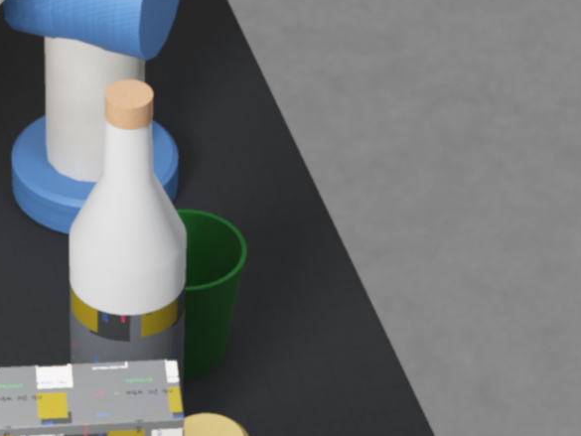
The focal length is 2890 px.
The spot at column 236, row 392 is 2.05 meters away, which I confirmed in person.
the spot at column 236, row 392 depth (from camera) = 2.05 meters.
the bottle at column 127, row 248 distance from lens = 1.86 meters.
